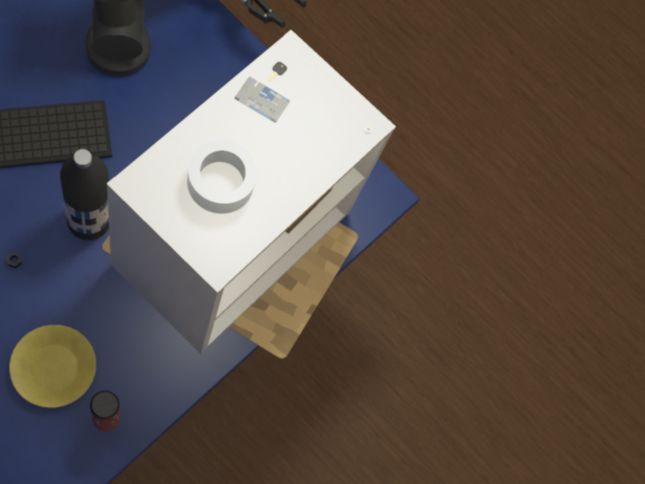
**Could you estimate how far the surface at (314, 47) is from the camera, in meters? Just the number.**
3.2

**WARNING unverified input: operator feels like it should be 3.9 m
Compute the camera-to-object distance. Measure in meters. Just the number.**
3.2

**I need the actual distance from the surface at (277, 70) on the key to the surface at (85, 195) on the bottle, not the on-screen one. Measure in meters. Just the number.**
0.4

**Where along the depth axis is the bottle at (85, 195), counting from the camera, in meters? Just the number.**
1.9

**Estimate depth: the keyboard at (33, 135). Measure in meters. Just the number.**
2.1

